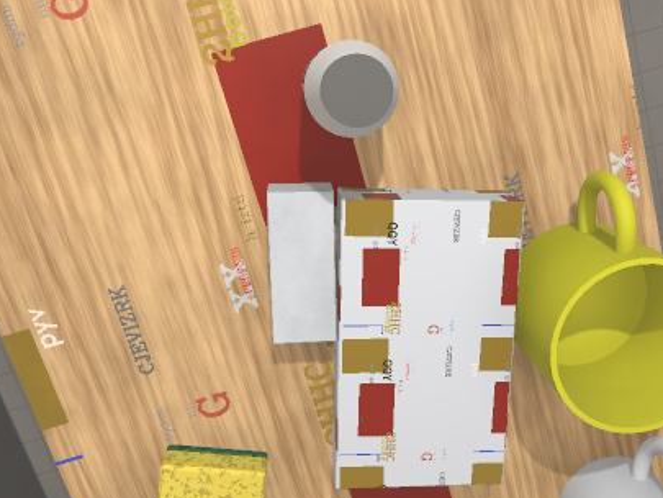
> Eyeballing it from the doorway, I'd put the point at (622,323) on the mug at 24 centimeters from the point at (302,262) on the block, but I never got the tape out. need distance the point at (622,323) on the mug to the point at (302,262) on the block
20.1 centimeters.
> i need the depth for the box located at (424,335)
39.9 centimeters.
